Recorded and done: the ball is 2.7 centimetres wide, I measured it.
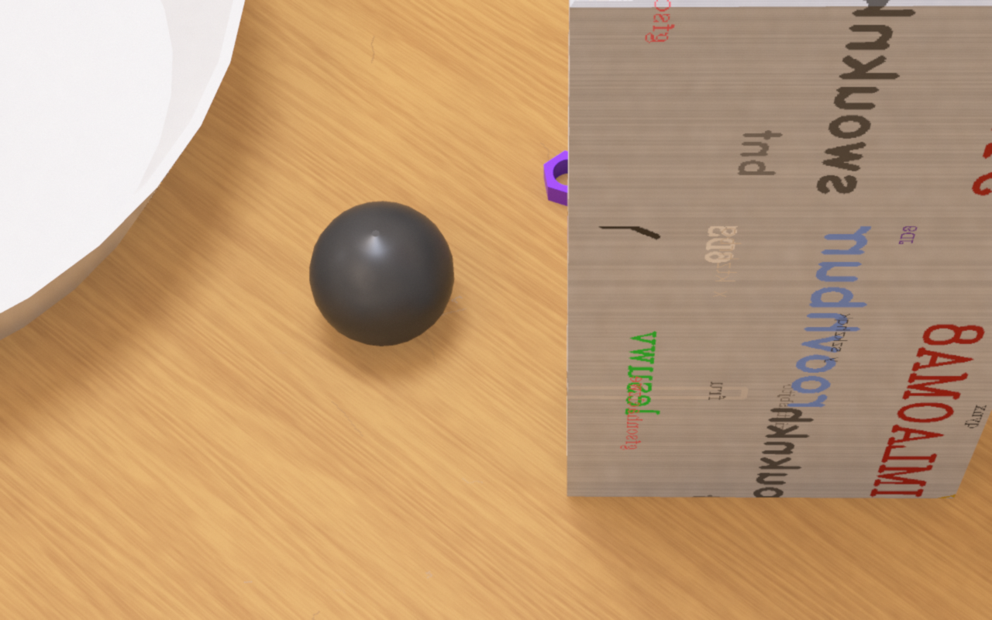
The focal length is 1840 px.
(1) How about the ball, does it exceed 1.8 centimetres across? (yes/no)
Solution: yes
